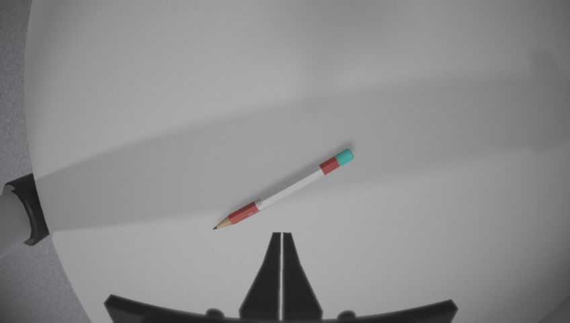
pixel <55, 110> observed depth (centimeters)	17.7
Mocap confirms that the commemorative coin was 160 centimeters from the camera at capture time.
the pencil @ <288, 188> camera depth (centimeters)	19.5
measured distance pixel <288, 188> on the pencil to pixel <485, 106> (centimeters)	22.2
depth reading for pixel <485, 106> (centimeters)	19.7
